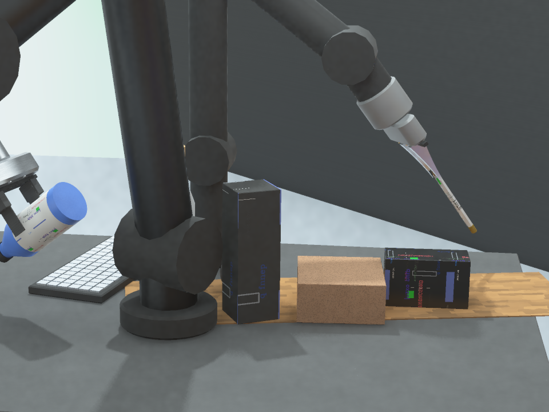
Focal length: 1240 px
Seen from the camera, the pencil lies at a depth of 2.04 m.
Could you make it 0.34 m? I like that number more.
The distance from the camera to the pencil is 2.04 m.
